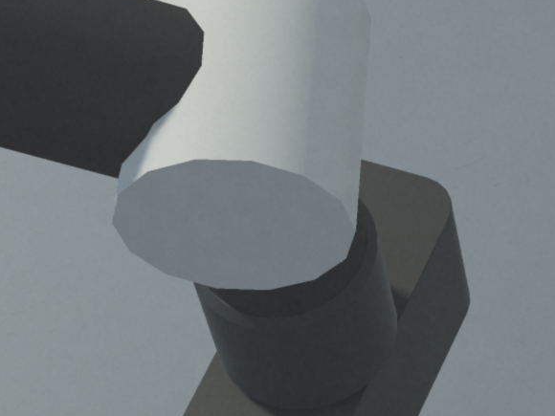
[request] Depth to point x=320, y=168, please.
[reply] around 32 inches
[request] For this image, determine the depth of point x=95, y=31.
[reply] around 32 inches
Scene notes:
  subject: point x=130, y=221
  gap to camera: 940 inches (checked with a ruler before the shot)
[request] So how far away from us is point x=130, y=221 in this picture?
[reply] It looks closer to 32.8 inches, so I'd double-check that 940 inches.
